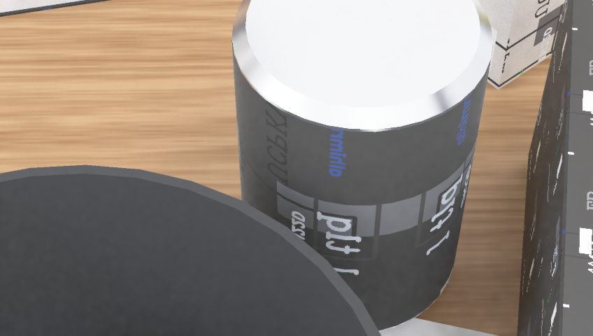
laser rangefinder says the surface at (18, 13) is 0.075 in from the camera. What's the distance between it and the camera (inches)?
Roughly 19.2 in. The 0.075 in figure must have the wrong number or unit.

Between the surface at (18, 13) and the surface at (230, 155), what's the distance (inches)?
4.8 in

